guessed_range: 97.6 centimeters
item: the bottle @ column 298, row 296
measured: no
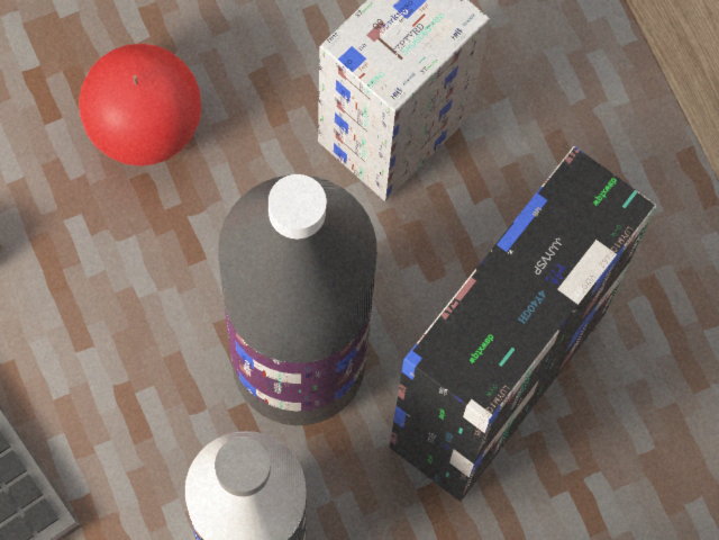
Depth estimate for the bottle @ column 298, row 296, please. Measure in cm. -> ~113.7 cm
